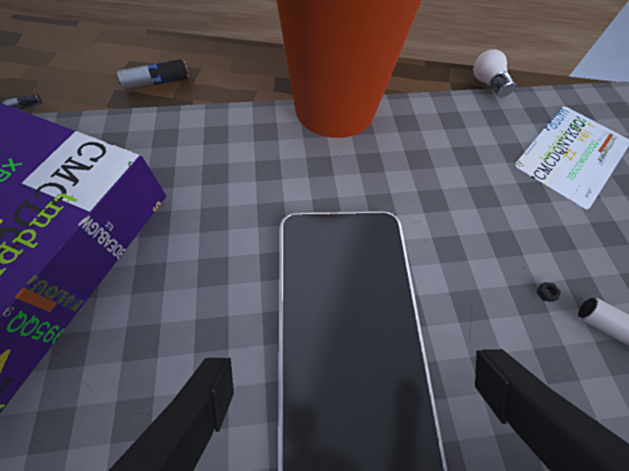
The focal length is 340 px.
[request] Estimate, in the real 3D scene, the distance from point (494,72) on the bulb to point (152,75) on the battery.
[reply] Roughly 263 millimetres.
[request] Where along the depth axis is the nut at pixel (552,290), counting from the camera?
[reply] Roughly 193 millimetres.
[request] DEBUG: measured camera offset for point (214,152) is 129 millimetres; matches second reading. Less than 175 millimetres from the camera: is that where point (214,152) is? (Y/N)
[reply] Y.
